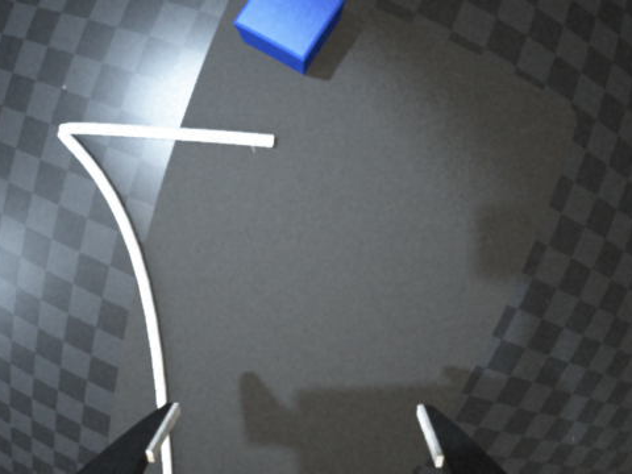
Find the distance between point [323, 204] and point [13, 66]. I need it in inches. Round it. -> 8 inches.
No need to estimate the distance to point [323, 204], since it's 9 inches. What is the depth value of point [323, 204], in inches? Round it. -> 9 inches.
